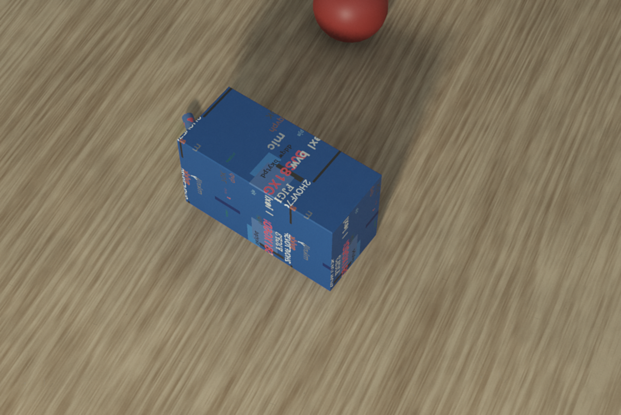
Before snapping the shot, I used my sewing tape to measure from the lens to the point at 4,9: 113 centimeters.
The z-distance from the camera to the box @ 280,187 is 91 centimeters.
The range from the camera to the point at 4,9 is 113 centimeters.
